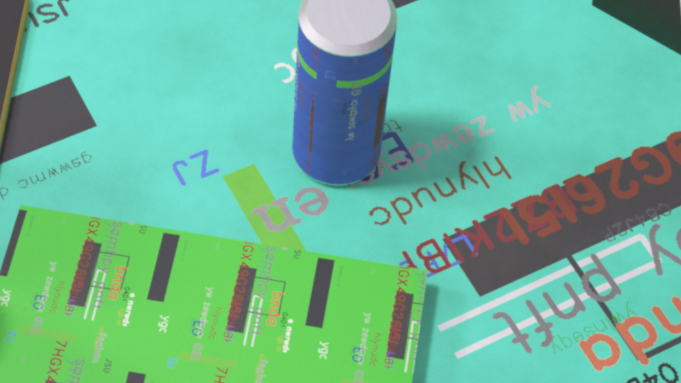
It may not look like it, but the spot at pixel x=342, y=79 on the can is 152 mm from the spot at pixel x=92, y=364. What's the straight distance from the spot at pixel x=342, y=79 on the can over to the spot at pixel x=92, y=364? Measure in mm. 152 mm
